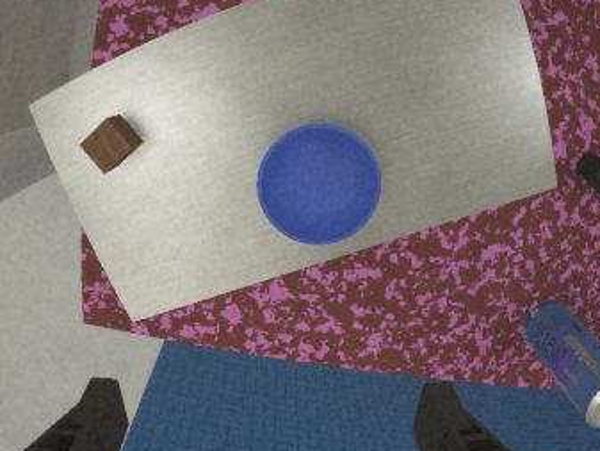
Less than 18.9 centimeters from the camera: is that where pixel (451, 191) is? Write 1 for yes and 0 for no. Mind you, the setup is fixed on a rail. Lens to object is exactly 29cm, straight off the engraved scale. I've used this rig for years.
0
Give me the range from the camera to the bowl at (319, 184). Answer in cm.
About 28.2 centimeters
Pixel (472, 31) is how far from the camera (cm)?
About 25.6 centimeters
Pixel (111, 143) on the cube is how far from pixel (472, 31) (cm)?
About 23.4 centimeters
